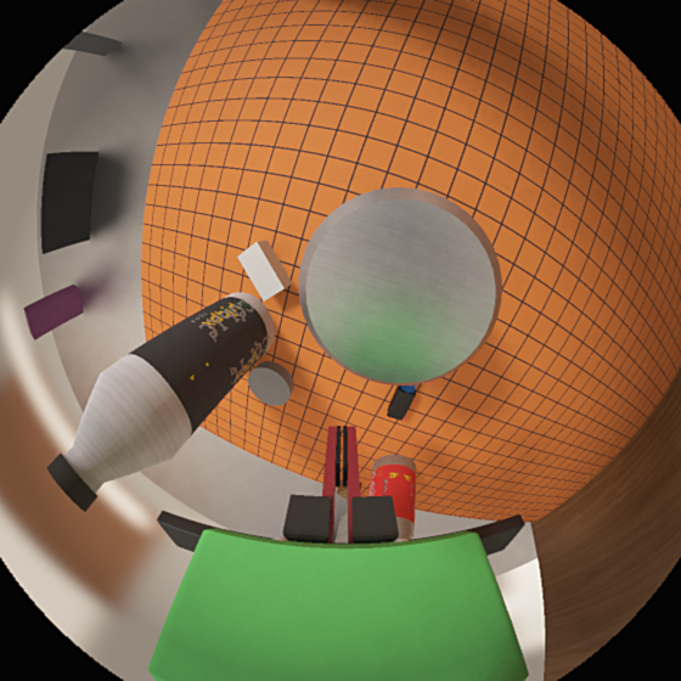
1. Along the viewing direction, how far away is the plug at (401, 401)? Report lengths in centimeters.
21.9 centimeters
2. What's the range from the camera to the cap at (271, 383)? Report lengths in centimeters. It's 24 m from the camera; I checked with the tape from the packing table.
It looks closer to 24.2 centimeters, so I'd double-check that 24 m.
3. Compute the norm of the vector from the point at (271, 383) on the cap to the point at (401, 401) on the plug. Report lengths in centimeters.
12.7 centimeters
